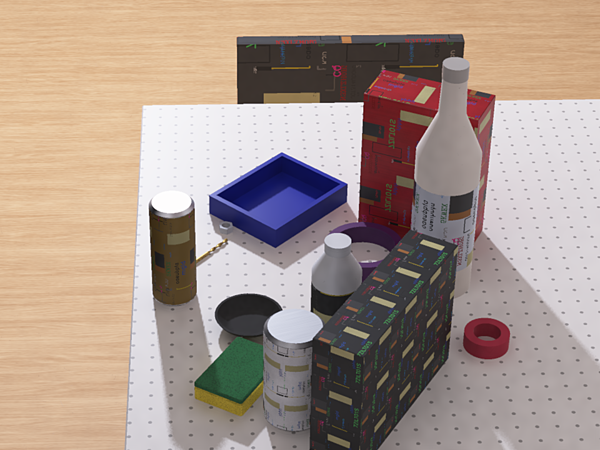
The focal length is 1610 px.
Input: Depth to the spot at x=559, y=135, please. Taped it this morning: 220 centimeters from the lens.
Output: 220 centimeters
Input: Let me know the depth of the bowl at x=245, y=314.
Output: 186 centimeters
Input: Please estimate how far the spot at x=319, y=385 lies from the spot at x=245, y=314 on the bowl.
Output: 27 centimeters
